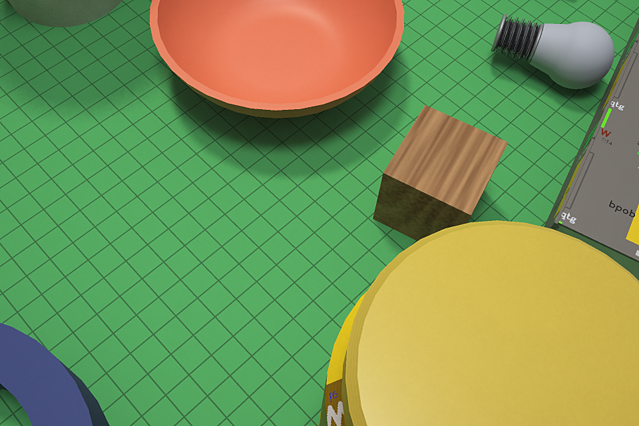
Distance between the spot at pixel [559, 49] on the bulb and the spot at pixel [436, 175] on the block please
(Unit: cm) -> Approximately 9.1cm.
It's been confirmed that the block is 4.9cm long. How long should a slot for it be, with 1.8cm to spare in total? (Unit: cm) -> That comes to 6.7cm.
